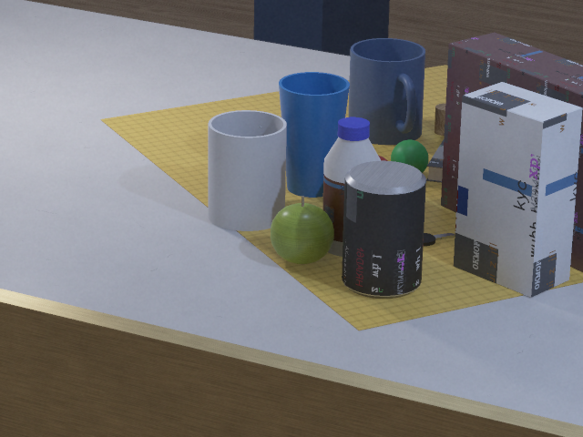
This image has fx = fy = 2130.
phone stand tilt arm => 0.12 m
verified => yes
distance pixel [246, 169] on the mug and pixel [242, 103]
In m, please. approx. 0.37 m
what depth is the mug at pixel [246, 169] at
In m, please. approx. 2.07 m
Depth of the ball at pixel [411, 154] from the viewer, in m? approx. 2.21 m
